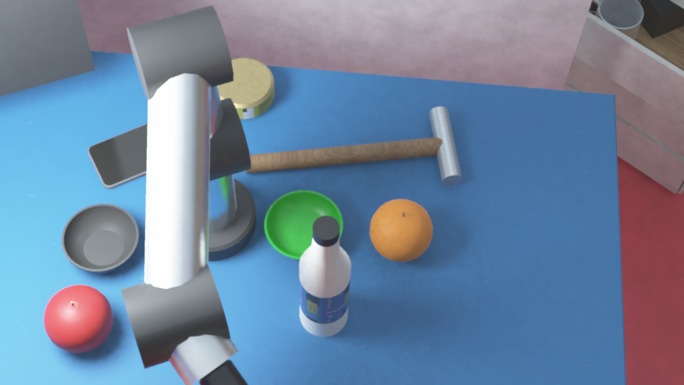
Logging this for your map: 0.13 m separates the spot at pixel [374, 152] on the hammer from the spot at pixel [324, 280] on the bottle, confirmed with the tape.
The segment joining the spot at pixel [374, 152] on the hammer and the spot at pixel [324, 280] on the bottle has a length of 0.13 m.
